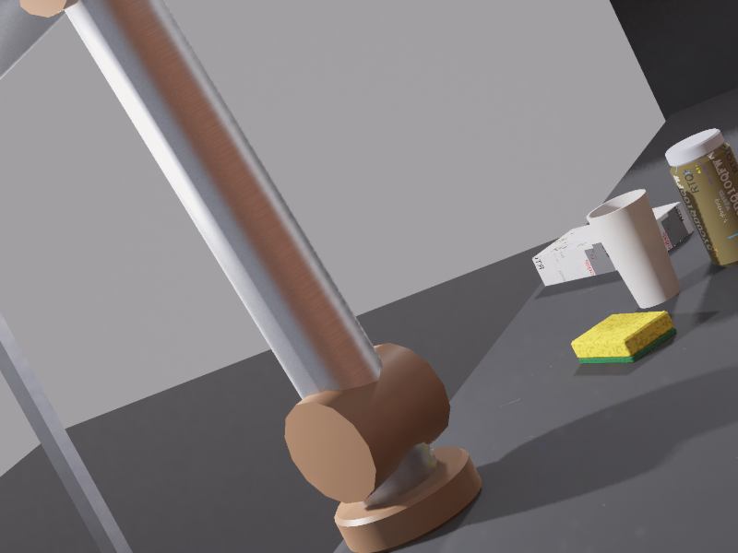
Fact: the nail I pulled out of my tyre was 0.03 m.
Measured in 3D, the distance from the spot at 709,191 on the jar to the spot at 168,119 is 0.61 m.
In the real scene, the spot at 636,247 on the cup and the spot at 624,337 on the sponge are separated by 0.16 m, point to point.
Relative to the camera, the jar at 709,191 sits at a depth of 1.79 m.
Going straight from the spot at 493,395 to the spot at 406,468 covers 0.31 m.
